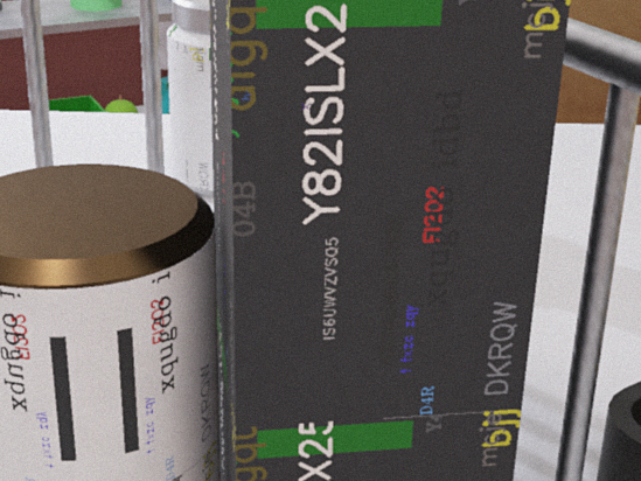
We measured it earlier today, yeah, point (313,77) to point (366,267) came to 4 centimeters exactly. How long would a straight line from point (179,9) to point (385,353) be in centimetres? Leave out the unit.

31.2

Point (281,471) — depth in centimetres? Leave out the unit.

22.9

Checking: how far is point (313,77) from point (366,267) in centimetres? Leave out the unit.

4

